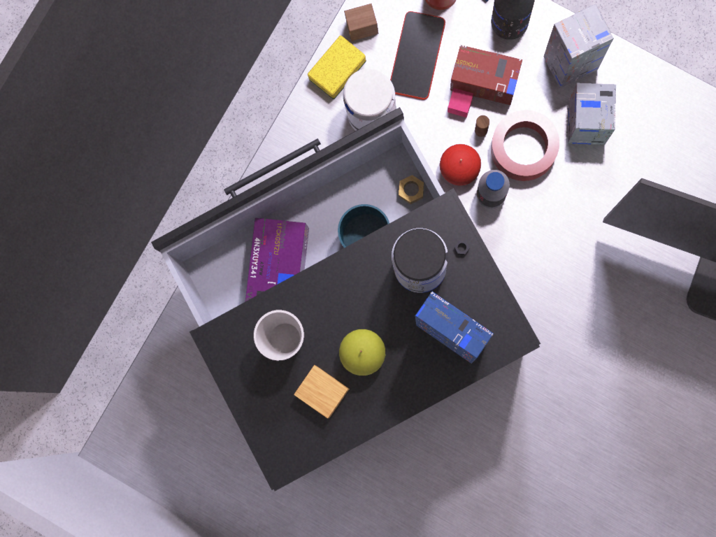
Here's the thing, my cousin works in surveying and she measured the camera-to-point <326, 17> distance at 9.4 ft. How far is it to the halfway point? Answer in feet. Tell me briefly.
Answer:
Going by the figure you gave, it's 4.7 ft.
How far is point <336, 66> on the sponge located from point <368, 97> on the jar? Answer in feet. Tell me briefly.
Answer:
Straight line: 0.5 ft.
